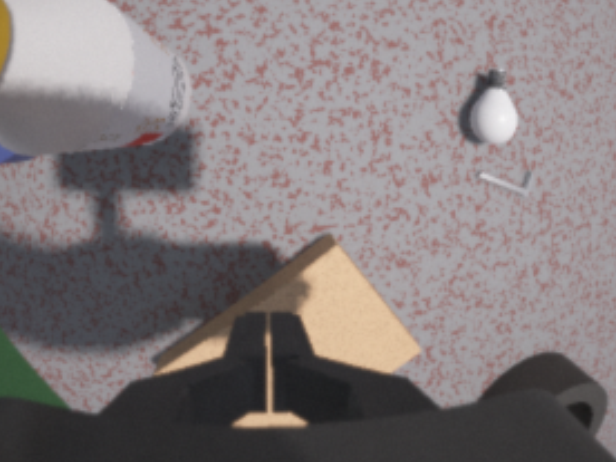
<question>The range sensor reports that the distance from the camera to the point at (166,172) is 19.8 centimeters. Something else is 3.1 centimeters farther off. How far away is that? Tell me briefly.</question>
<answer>It works out to 22.9 centimeters.</answer>
